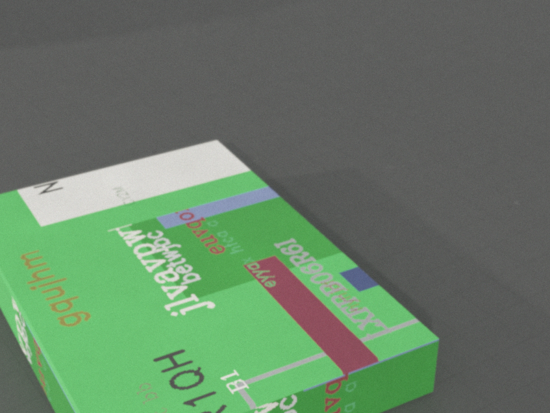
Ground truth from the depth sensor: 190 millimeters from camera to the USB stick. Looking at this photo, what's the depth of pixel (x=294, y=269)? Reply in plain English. Depth: 292 millimeters.
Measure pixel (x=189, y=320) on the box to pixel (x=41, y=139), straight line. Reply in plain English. About 173 millimeters, straight-line.
